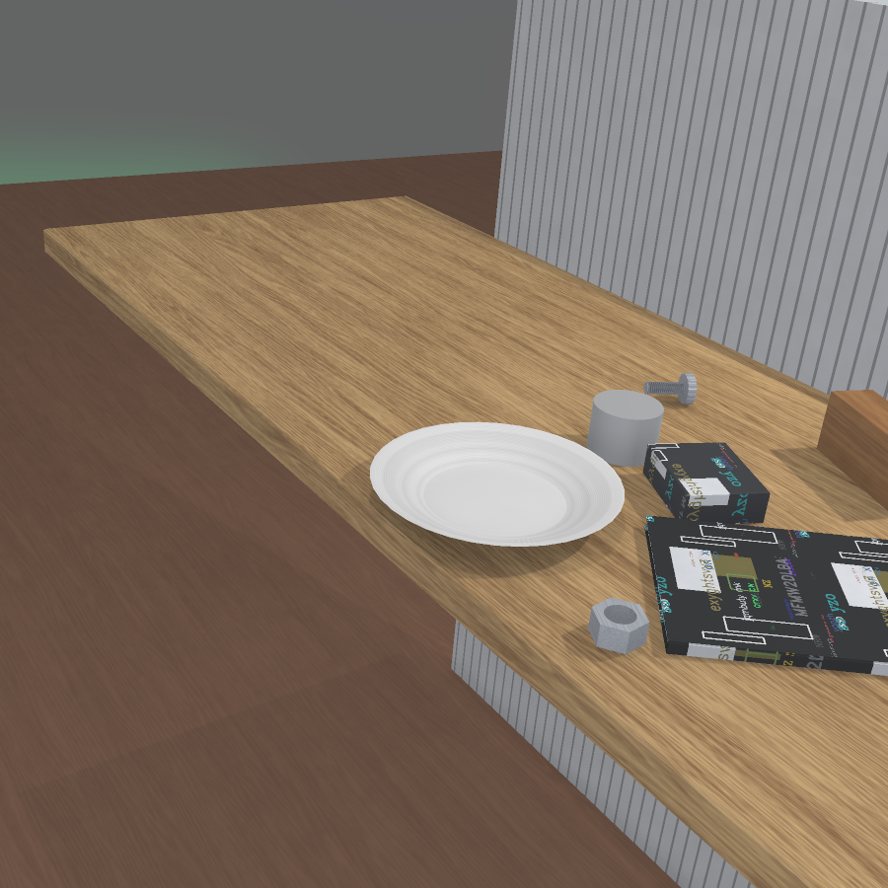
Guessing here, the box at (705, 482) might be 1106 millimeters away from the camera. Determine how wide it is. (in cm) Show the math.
Distance from the camera ~ 86.4 cm
Endpoints: (650, 482), (761, 482)
Size in pixels = 761 - 650 = 111 px
Focal length ~ 1120 px
Actual size = distance from the camera * size in pixels / focal length = 86.4 * 111 / 1120 = 8.6 cm
